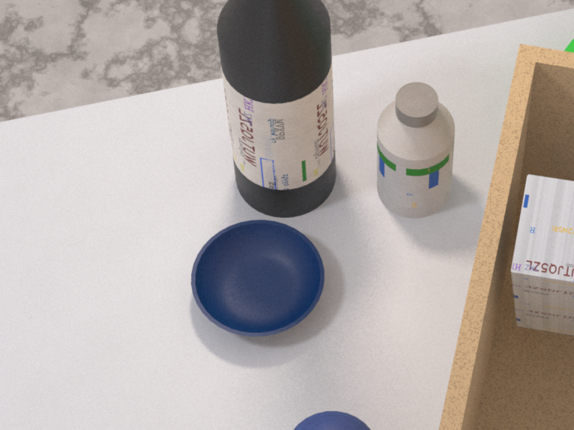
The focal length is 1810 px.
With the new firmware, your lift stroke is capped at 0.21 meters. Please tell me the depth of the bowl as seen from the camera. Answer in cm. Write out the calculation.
True size ≈ 9.5 cm
Endpoints: (191, 278), (324, 278)
Size in pixels = 324 − 191 = 133 px
Distance = focal length × true size / size in pixels = 1810 × 9.5 / 133 = 129.3 cm
